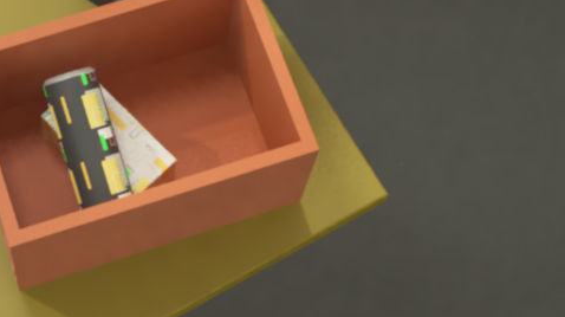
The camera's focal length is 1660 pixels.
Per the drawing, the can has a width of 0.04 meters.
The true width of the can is 0.04 meters.
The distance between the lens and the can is 1.25 meters.
